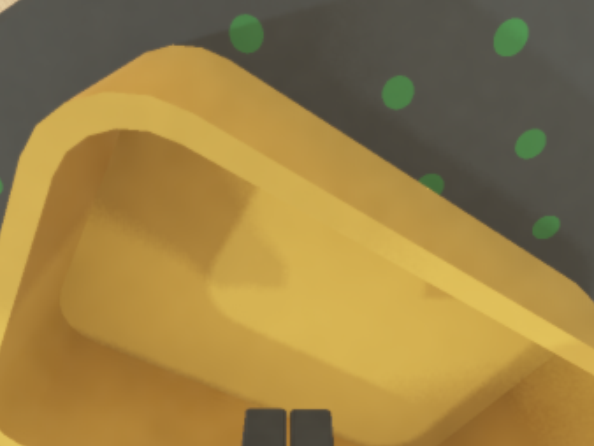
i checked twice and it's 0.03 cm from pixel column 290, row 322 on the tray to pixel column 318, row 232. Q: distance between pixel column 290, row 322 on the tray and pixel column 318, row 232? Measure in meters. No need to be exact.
That 0.03 cm doesn't fit this picture. I'd estimate 0.03 m.
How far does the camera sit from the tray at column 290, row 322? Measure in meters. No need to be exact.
0.15 m
